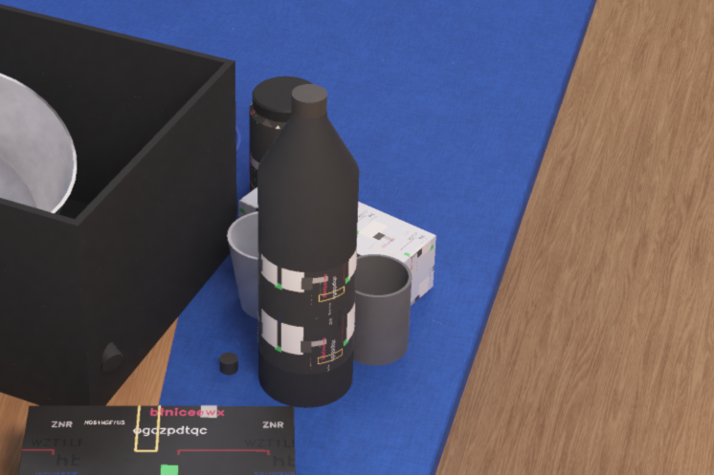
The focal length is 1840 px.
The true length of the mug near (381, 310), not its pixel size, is 0.1 m.
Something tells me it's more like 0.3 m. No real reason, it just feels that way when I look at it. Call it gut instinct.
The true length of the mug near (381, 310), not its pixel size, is 0.1 m.
